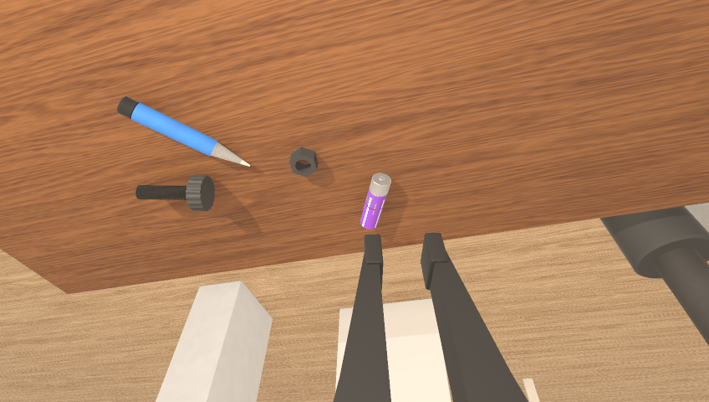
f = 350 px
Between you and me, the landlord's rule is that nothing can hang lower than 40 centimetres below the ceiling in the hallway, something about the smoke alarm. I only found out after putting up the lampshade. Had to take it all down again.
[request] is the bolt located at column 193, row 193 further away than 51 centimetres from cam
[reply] Nope
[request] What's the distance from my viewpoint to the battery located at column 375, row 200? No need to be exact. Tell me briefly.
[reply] Approximately 39 centimetres.
